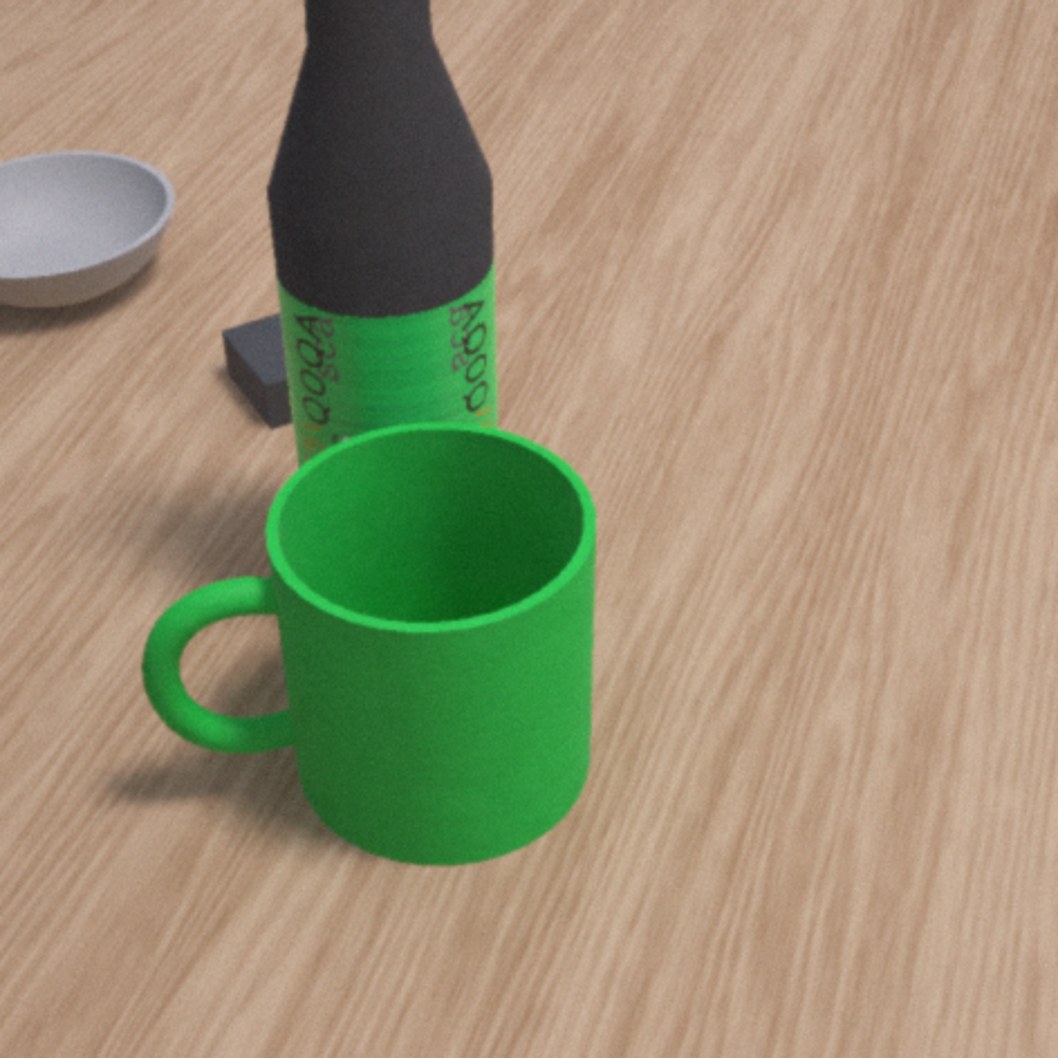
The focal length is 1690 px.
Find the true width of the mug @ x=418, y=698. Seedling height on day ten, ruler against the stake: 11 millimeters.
About 102 millimeters.

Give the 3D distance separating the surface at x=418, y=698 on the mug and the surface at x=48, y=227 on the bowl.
About 380 millimeters.

